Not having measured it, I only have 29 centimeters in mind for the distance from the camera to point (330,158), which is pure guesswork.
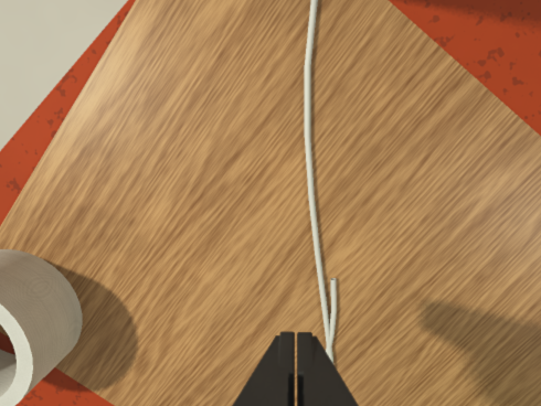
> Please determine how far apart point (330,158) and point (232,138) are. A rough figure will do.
~6 centimeters.
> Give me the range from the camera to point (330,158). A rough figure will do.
~22 centimeters.
